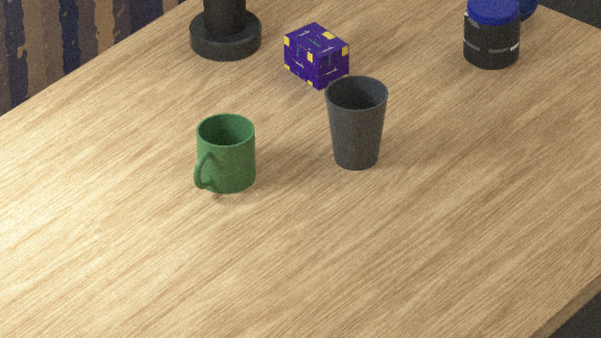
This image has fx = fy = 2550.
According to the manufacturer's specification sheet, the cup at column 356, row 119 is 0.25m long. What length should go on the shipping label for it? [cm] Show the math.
True size ~ 25.0 cm (from the question)
Answer: 25.0 cm
